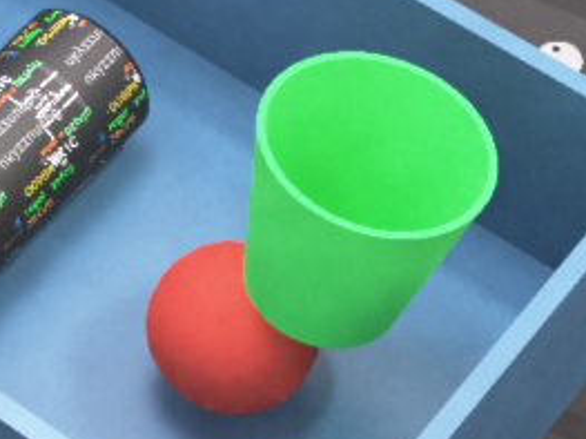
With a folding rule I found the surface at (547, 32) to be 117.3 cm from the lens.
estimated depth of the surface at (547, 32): 117.3 cm
